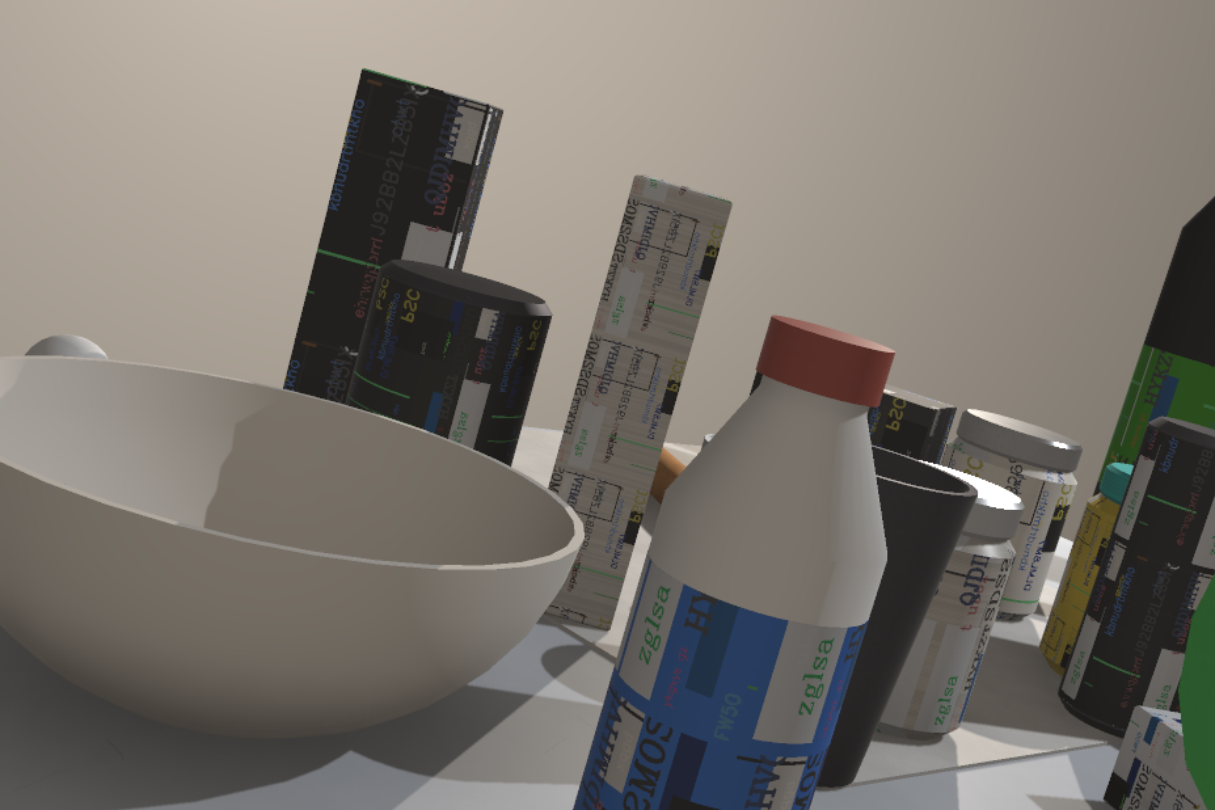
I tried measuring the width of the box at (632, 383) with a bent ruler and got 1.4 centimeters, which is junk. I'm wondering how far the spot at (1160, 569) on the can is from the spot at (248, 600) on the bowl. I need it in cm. About 41.8 centimeters apart.
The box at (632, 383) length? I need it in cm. It comes to about 17.2 centimeters.
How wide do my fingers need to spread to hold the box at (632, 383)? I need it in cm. That'd be about 3.7 centimeters.
